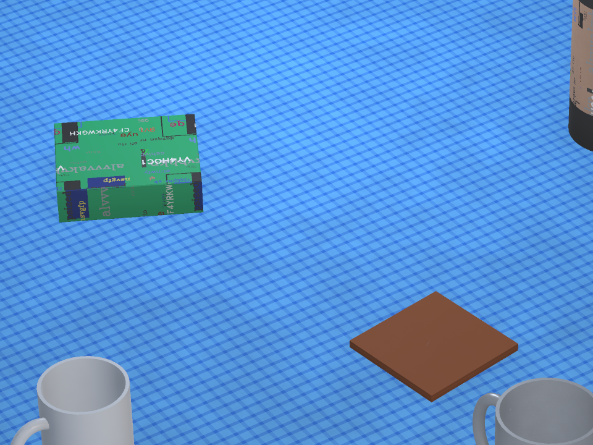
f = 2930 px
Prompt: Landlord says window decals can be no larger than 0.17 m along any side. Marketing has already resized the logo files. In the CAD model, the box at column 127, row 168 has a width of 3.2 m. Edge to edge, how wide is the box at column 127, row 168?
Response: 3.2 m can't be right. It looks like about 0.13 m.

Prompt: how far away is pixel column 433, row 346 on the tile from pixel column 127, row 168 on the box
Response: My estimate is 0.36 m.

